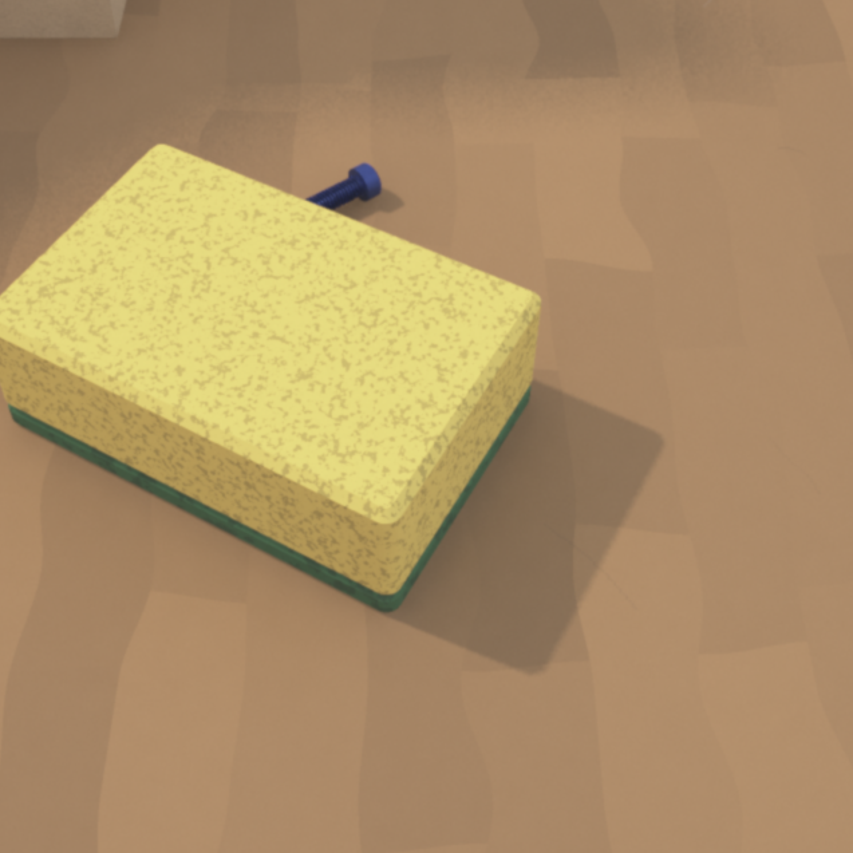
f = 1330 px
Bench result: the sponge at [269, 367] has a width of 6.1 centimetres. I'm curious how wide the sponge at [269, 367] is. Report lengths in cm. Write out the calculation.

Actual size ~ 6.1 cm (as stated)
So the width is 6.1 cm.
